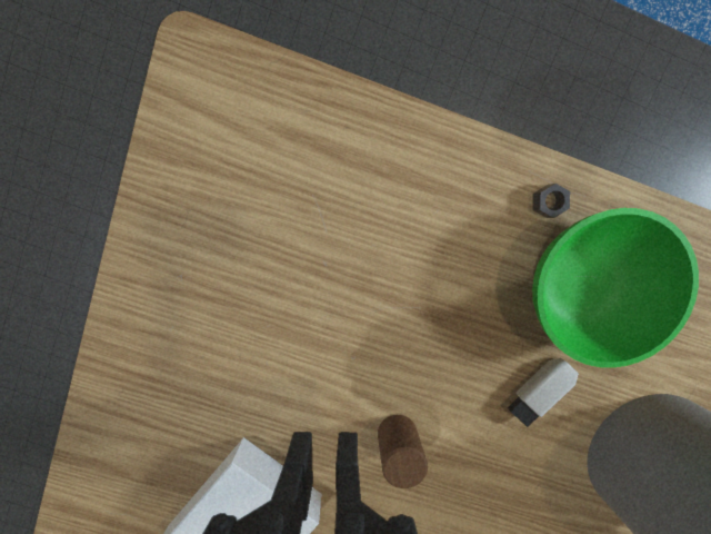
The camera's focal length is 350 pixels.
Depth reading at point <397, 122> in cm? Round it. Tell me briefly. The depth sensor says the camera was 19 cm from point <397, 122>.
According to the information above, 19 cm.
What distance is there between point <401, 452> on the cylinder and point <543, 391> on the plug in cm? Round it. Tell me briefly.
Straight line: 9 cm.
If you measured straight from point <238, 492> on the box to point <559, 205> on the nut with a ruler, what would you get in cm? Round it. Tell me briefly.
24 cm
